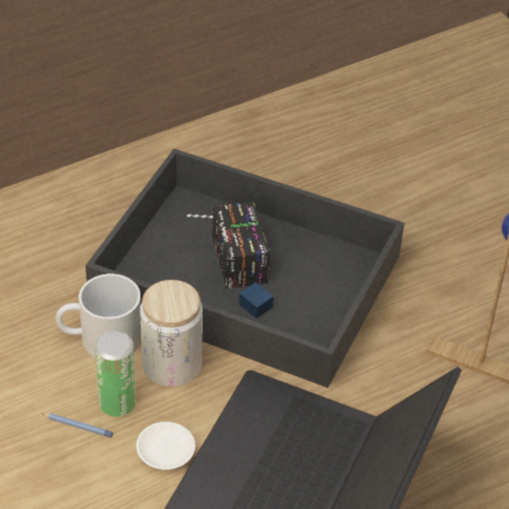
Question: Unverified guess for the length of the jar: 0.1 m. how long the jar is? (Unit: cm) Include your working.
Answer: Distance from the camera: about 200.6 cm
Edge pixels: (171, 280), (171, 385)
Apparent span = 385 - 280 = 105 px
Focal length: about 1400 px
Physical span = distance from the camera * apparent span / focal length = 200.6 * 105 / 1400 = 15.0 cm
